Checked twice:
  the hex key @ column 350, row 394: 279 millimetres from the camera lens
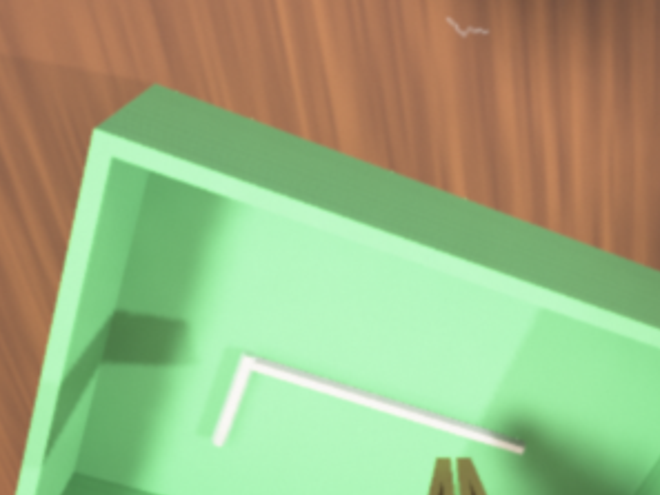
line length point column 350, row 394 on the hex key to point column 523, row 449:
72 millimetres
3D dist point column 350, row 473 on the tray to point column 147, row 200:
133 millimetres
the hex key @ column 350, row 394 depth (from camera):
279 millimetres
